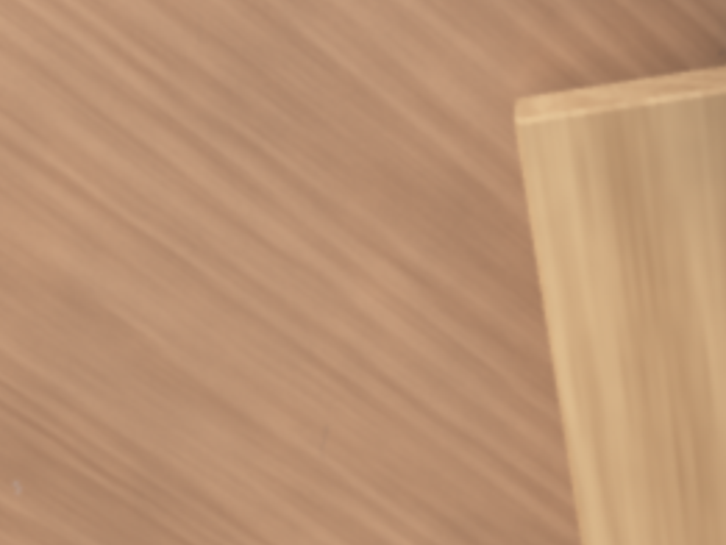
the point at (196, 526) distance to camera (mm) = 227
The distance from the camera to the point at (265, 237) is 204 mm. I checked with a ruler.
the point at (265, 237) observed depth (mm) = 204
